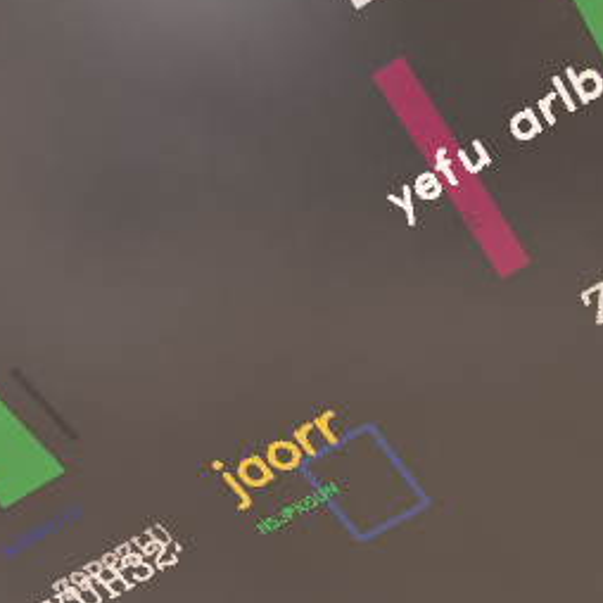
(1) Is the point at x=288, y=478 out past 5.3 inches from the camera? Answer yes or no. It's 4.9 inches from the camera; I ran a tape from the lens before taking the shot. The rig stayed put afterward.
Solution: no
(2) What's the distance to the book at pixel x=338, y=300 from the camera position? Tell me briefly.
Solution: 4.5 inches.
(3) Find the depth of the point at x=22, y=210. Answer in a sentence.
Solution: That's 4.5 inches.
